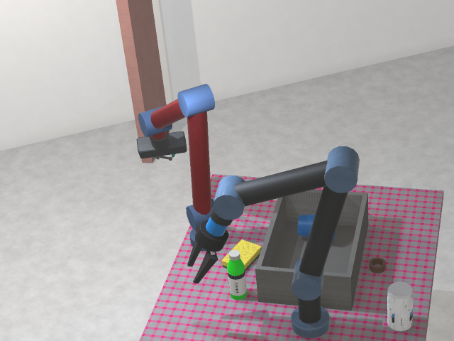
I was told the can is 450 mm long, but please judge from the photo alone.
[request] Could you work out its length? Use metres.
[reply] ~0.13 metres
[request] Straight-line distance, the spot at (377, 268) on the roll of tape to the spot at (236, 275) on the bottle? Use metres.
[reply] ~0.41 metres
